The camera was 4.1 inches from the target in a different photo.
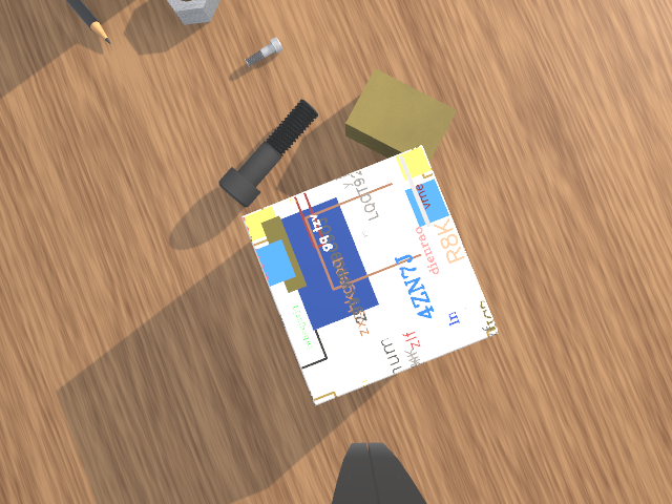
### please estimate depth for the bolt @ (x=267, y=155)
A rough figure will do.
11 inches.

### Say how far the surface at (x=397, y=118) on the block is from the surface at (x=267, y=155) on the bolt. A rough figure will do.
3 inches.

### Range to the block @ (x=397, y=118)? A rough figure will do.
11 inches.

